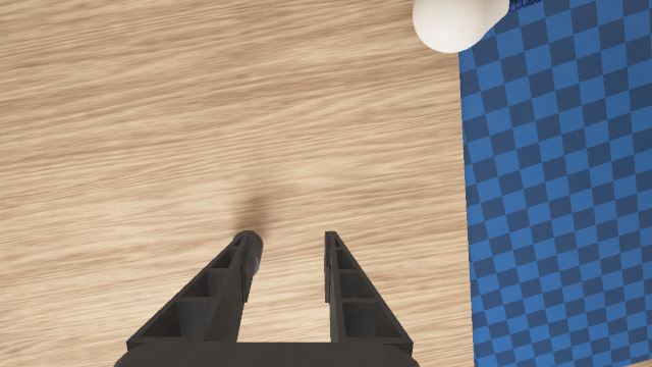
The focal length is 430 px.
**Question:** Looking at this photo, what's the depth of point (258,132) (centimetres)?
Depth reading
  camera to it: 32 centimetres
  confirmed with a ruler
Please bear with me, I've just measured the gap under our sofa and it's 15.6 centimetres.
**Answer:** 32 centimetres

